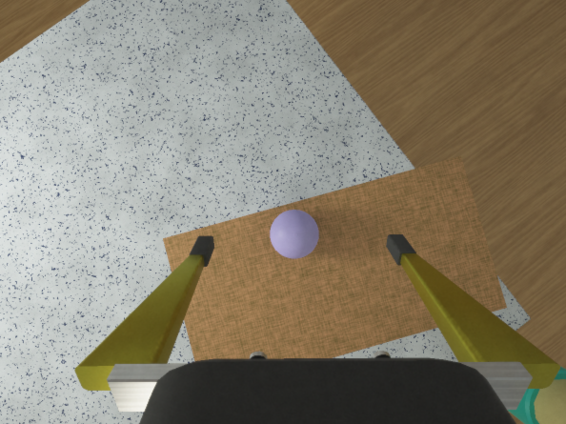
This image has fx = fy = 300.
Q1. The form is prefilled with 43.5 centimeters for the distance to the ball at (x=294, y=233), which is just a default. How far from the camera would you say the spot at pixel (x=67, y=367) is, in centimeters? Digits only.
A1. 38.6

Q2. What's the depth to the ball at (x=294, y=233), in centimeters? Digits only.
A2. 33.9

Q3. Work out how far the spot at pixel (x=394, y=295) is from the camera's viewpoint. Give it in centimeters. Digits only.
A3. 39.8

